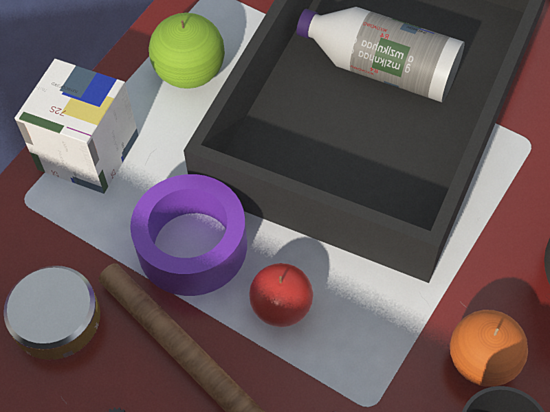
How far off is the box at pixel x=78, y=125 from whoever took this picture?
approximately 90.1 centimetres
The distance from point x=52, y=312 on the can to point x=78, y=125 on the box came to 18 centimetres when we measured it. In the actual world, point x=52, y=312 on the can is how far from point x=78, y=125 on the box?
18 centimetres
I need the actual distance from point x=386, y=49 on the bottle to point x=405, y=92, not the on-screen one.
approximately 6.6 centimetres
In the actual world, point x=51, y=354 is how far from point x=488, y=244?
approximately 43.5 centimetres
